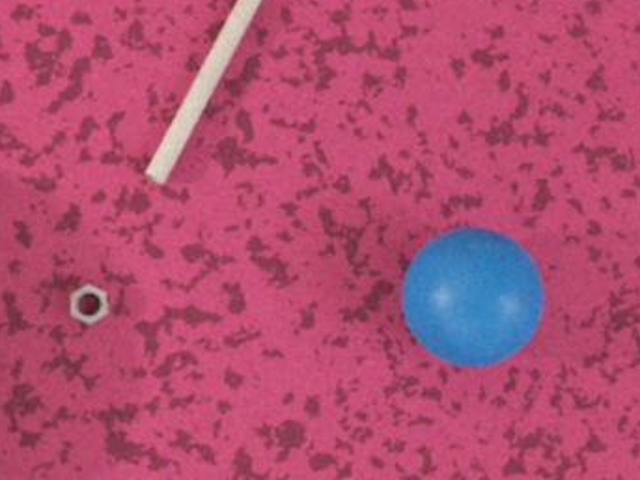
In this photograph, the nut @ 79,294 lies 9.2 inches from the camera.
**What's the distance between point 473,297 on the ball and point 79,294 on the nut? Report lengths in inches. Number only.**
3.8

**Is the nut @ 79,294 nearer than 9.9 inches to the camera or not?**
Yes

